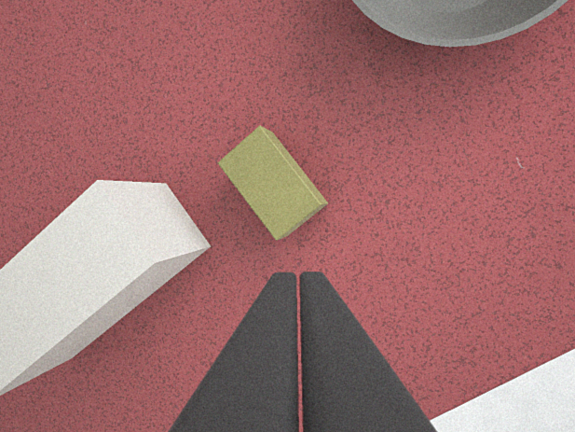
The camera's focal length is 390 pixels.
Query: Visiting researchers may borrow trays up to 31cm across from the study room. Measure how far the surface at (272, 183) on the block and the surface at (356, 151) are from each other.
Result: 5.2cm.
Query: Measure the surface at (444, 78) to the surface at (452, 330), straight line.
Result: 13.6cm.
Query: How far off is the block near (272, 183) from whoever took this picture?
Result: 20.8cm.
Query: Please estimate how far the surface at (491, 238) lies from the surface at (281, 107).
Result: 13.7cm.
